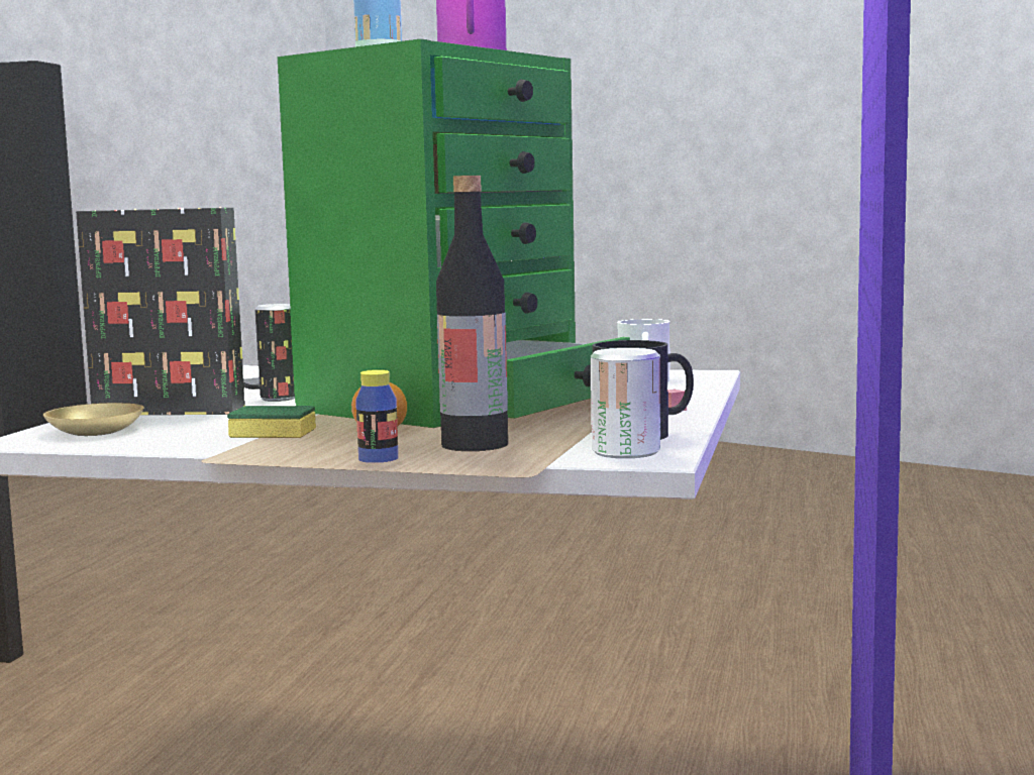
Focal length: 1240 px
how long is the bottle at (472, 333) 0.3 meters.
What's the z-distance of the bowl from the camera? About 1.49 meters from the camera.
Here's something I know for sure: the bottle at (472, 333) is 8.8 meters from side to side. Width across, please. I think there's been a mix-up: it looks like 0.07 meters, not 8.8 meters.
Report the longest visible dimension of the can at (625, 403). It's 0.12 meters long.
